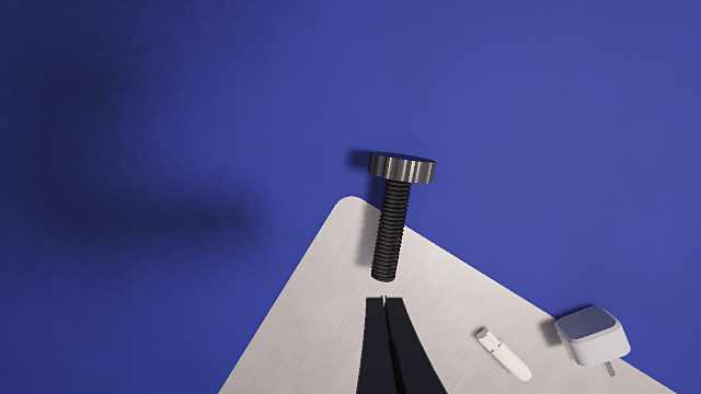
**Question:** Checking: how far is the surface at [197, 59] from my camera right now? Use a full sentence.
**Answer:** The camera sees the surface at [197, 59] at a depth of 26.6 centimeters.

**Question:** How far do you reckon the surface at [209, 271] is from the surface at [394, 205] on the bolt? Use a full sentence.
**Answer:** The Euclidean distance from the surface at [394, 205] on the bolt to the surface at [209, 271] measures 17.9 centimeters.

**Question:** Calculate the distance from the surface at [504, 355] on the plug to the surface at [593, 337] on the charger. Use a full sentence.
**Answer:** The 3D distance between the surface at [504, 355] on the plug and the surface at [593, 337] on the charger comes to 6.6 centimeters.

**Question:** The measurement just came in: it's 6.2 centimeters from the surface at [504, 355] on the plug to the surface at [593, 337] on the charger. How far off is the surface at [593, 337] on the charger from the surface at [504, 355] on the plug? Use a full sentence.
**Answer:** The Euclidean distance from the surface at [504, 355] on the plug to the surface at [593, 337] on the charger measures 6.2 centimeters.

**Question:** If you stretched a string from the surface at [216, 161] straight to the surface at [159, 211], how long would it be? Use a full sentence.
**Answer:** The direct distance between the surface at [216, 161] and the surface at [159, 211] works out to 6.6 centimeters.

